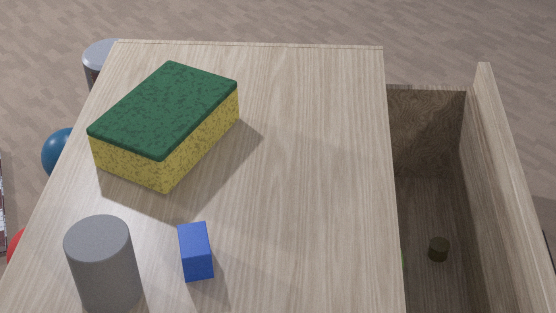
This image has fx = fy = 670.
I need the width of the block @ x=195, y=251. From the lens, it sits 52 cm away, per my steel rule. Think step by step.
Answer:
Depth ≈ 52.0 cm (as stated)
Edges: (180, 254), (210, 249)
Size in pixels = sqrt((210 - 180)^2 + (254 - 249)^2) = 30 px
True size = depth * size in pixels / focal length = 52.0 * 30 / 670 = 2.3 cm
